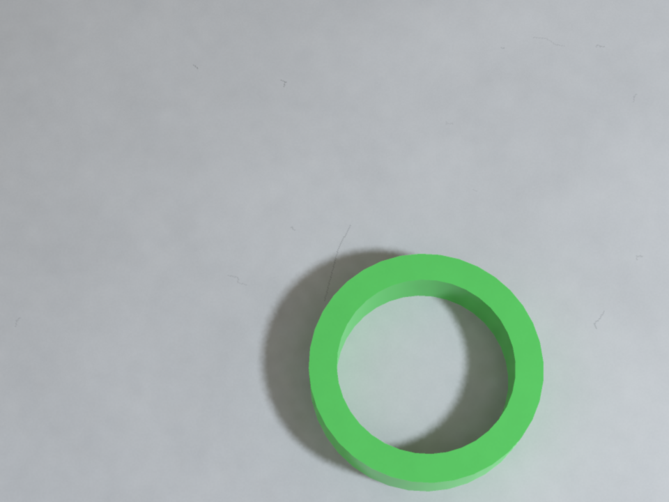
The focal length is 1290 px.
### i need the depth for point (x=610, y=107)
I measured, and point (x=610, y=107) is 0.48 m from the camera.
0.48 m

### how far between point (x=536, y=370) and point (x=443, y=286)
around 0.043 m

